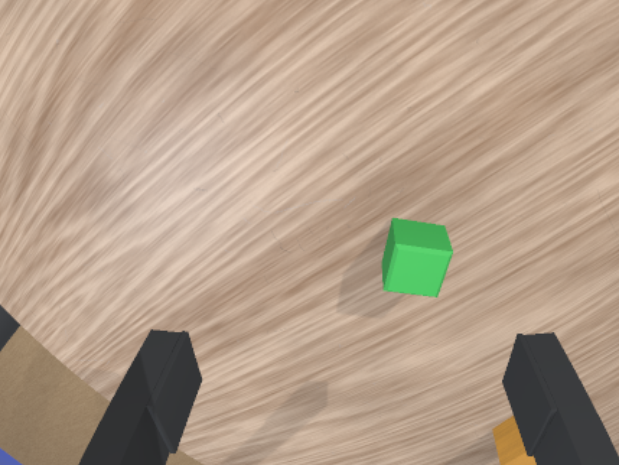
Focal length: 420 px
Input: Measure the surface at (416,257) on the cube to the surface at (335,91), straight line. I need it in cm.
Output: 7.1 cm
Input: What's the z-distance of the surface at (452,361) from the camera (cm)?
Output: 21.8 cm
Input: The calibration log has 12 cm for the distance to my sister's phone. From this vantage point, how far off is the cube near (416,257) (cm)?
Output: 15.6 cm
